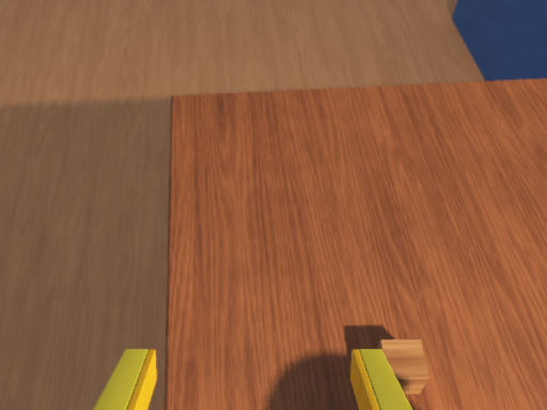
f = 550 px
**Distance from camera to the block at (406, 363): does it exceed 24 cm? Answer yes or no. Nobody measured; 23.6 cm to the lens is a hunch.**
Yes

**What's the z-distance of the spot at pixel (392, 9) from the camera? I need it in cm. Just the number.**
225.4

